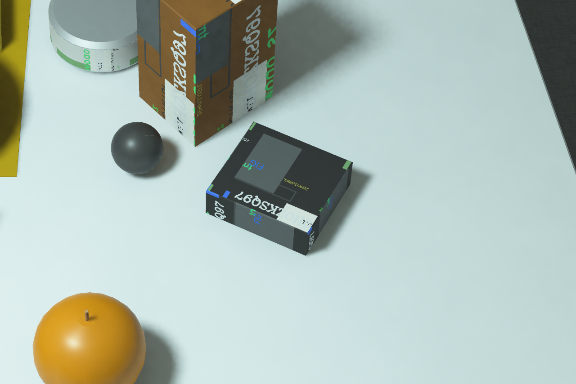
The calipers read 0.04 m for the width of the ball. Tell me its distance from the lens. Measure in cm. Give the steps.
Actual size = 4.0 cm (given)
Edges: (110, 148), (163, 148)
Apparent size = 163 - 110 = 53 px
Focal length ≈ 1720 px
Depth = focal length · actual size / apparent size = 1720 · 4.0 / 53 = 129.8 cm
